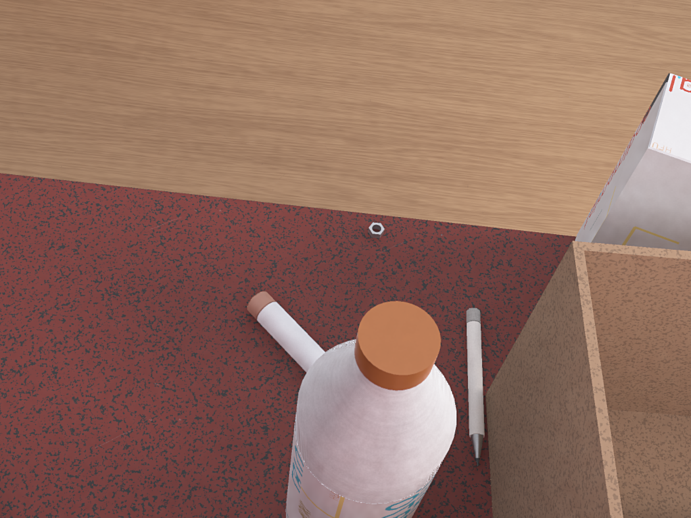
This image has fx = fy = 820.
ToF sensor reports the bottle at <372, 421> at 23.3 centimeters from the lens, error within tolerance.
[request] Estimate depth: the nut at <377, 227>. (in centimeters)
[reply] 43.2
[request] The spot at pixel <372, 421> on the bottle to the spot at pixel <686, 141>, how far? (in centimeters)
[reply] 18.1
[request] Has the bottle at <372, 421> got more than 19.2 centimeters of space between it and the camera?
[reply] yes
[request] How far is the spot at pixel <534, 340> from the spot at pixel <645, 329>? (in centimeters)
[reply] 4.5
